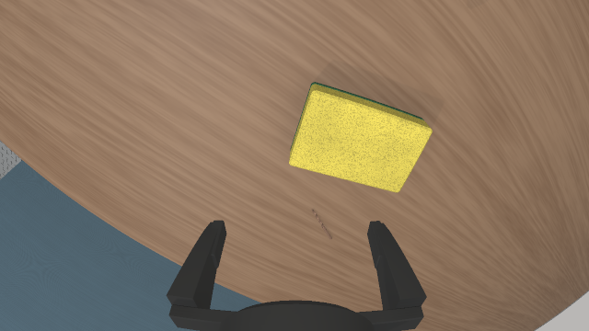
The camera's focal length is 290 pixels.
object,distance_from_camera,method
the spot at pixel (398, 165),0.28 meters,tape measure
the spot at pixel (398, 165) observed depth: 0.28 meters
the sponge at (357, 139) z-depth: 0.266 meters
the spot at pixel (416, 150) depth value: 0.269 meters
